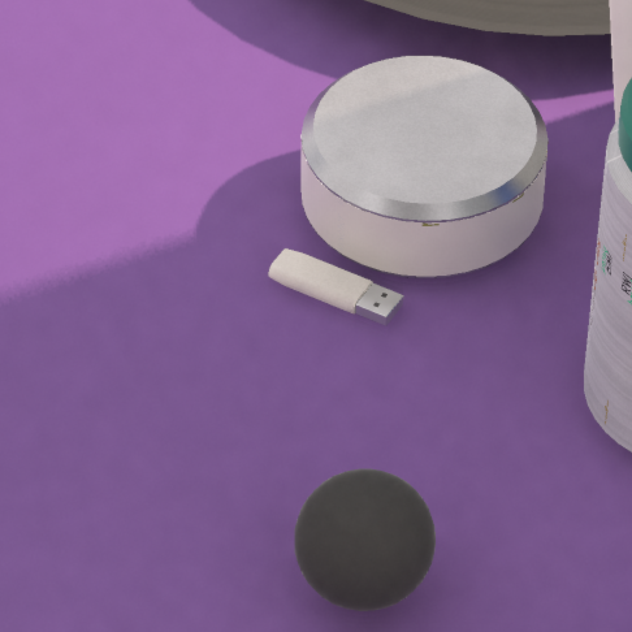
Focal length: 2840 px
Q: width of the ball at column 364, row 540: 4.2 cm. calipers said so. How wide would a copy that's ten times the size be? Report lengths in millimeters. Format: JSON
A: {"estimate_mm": 420}
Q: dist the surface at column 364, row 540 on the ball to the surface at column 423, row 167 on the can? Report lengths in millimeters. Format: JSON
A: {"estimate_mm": 169}
